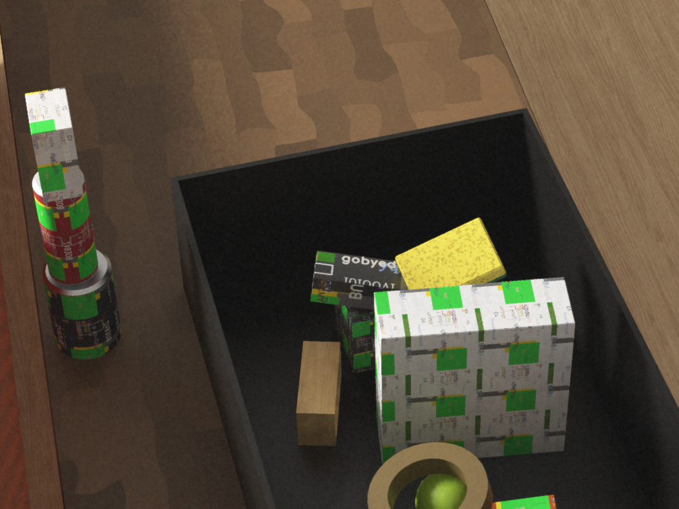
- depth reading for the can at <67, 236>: 6.5ft
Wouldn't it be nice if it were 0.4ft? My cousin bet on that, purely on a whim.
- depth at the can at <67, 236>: 6.5ft
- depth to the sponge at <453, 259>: 6.5ft
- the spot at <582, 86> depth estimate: 11ft
